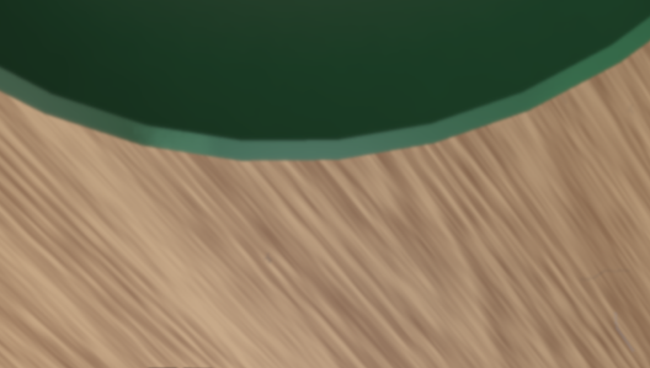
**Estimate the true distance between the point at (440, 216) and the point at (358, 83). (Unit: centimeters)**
The direct distance between the point at (440, 216) and the point at (358, 83) works out to 5.6 centimeters.

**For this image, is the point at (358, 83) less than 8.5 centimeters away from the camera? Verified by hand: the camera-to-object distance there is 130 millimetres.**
No

